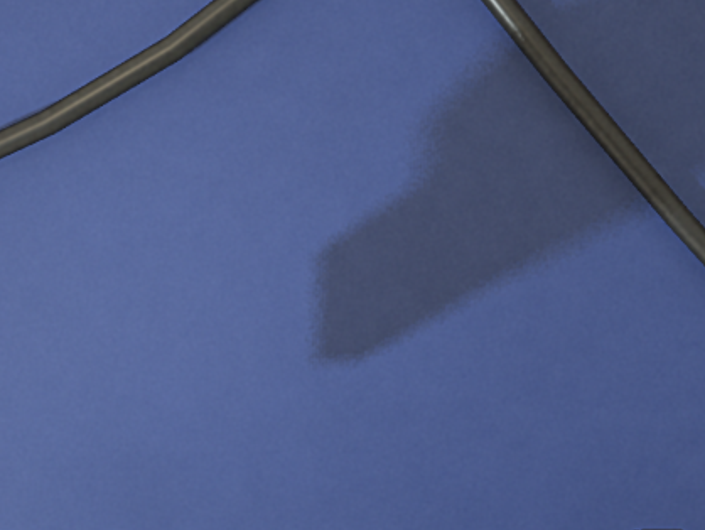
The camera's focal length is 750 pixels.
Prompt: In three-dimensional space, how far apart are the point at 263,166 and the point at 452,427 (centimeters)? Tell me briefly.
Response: approx 7.5 cm

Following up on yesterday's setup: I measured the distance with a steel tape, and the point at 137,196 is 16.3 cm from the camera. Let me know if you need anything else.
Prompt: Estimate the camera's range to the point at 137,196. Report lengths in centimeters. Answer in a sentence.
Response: It's 16.3 cm away.

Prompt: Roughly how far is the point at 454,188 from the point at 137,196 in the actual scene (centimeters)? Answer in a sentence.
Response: It comes to 7 cm.

